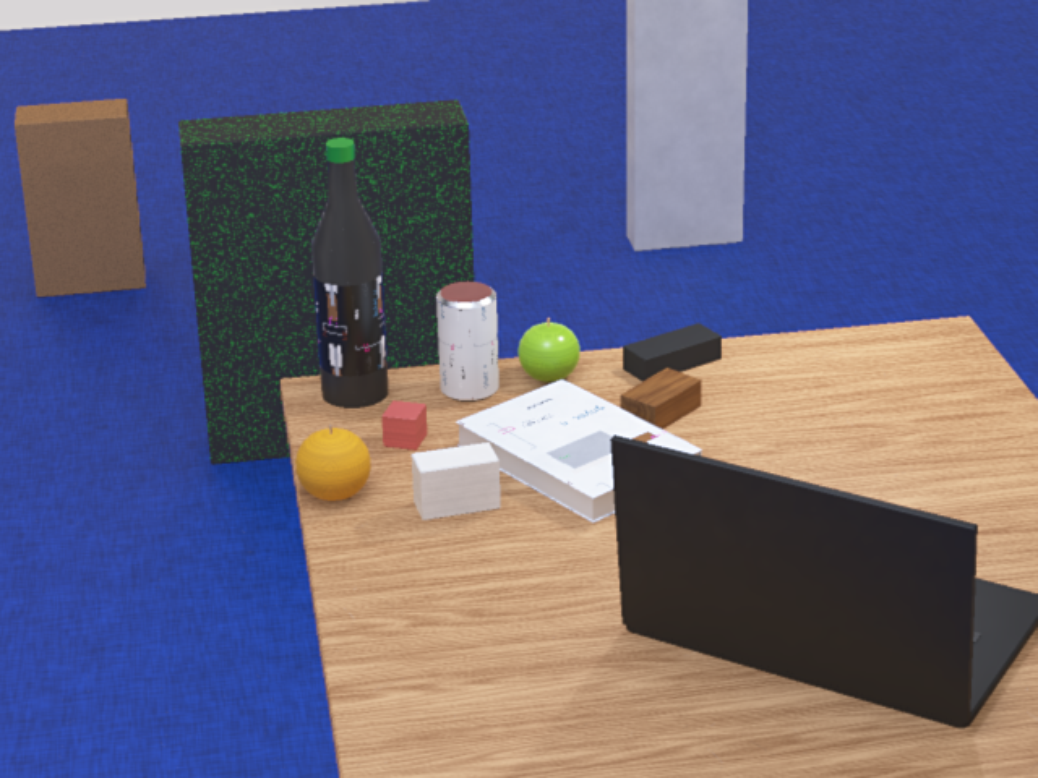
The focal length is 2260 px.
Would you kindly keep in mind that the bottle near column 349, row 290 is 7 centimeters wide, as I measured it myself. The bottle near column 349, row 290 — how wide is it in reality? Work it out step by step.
True size = 7.0 cm (as stated)
No estimate is needed, so the answer is 7.0 cm.
